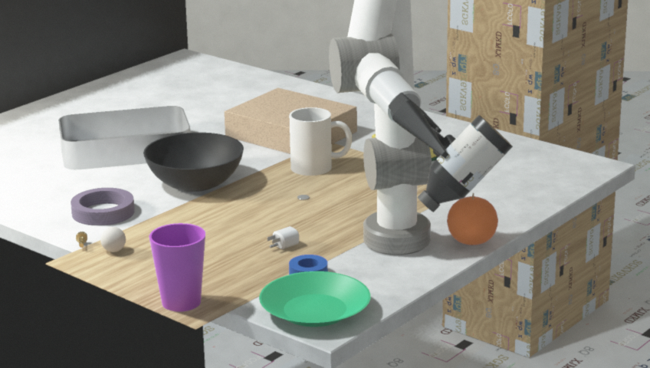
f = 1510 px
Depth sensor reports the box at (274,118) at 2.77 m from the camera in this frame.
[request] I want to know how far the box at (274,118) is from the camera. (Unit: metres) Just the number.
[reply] 2.77
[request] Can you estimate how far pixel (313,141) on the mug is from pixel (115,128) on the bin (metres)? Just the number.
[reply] 0.43
